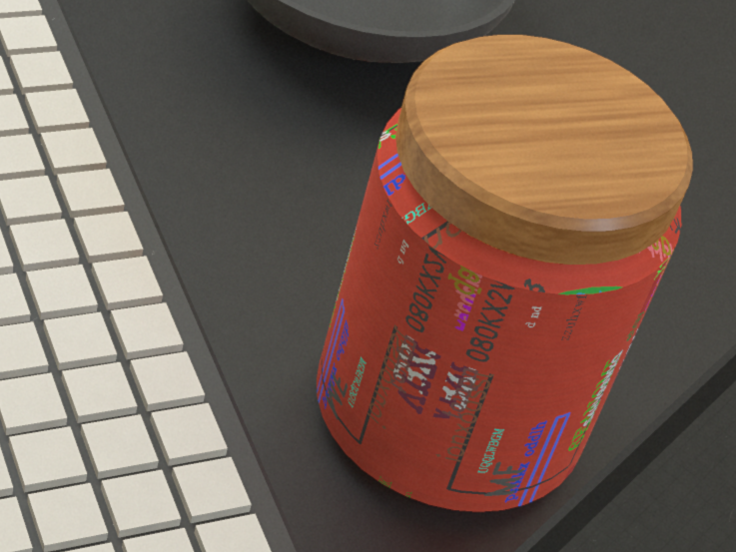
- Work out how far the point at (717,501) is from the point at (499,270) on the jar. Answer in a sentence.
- I'd say 140.2 cm.
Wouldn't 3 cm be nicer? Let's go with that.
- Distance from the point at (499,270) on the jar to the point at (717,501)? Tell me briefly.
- Just about 140.2 cm.
